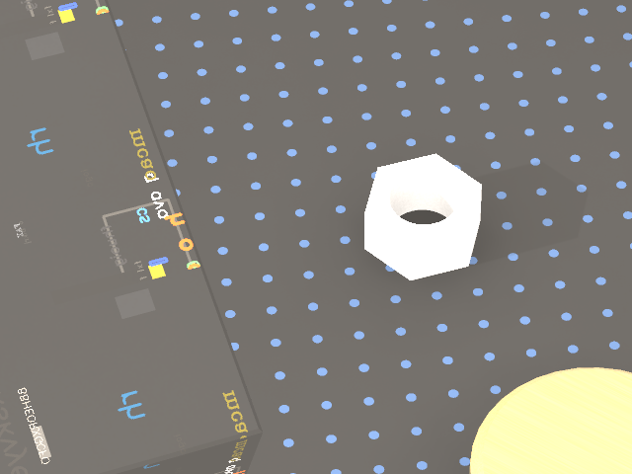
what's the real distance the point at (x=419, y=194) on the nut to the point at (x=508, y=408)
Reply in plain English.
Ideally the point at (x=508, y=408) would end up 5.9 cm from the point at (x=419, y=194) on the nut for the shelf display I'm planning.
Straight line: 12.5 cm.
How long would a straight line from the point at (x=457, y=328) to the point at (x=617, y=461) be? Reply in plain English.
10.5 cm
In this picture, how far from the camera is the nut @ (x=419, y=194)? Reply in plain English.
I'd say 123.4 cm.
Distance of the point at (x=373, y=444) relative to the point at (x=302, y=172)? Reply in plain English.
My estimate is 12.9 cm.
